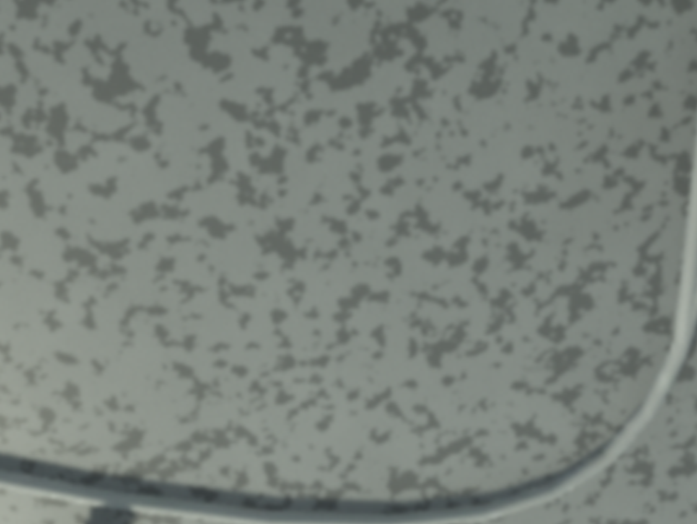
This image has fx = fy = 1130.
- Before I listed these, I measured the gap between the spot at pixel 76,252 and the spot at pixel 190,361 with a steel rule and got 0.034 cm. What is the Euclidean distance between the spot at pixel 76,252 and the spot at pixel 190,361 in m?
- 0.034 cm can't be right. It looks like about 0.034 meters.
